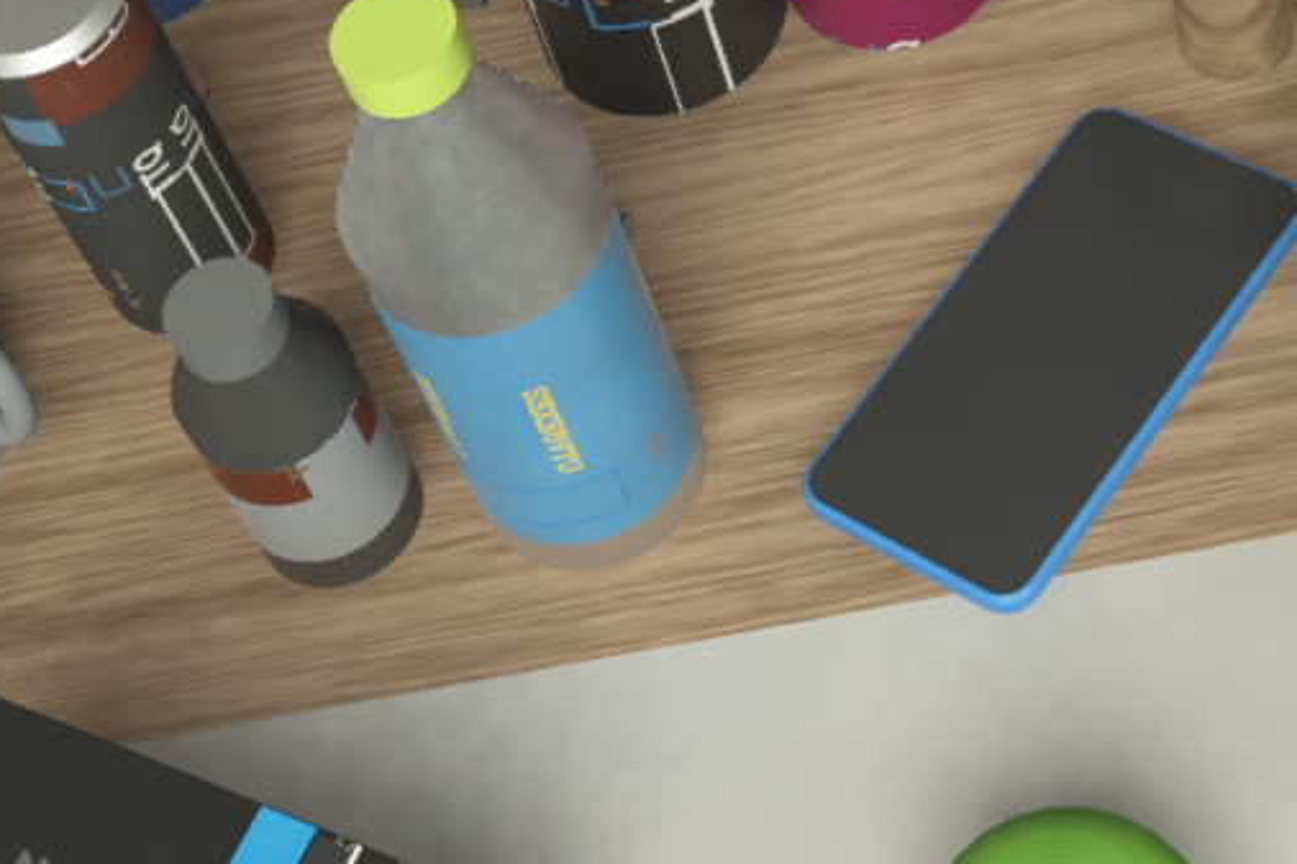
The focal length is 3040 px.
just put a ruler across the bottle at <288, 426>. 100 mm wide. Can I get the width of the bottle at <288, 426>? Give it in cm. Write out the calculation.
Real size: about 10.0 cm (given)
No estimate is needed, so the answer is 10.0 cm.
